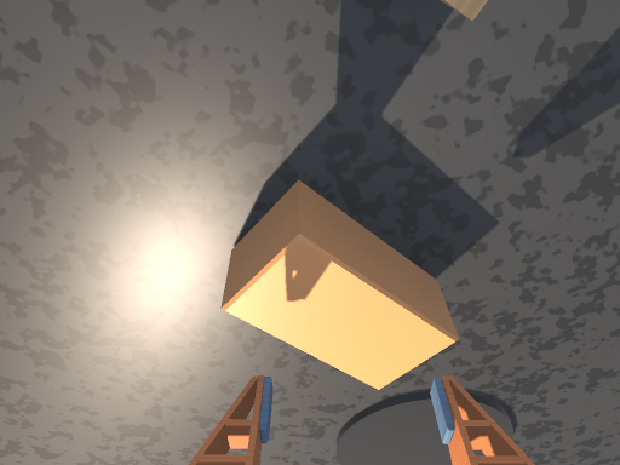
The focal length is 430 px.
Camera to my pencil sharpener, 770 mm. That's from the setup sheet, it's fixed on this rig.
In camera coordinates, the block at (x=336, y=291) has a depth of 124 mm.
